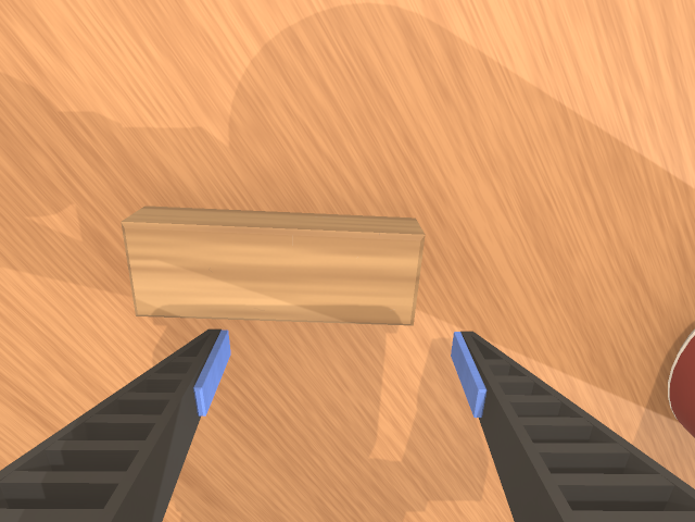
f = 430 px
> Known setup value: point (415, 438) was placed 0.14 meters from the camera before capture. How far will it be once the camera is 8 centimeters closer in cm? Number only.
6
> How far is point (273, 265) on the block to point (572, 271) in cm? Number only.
8.1
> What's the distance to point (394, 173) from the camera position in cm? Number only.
10.7
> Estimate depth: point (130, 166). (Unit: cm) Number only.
10.4
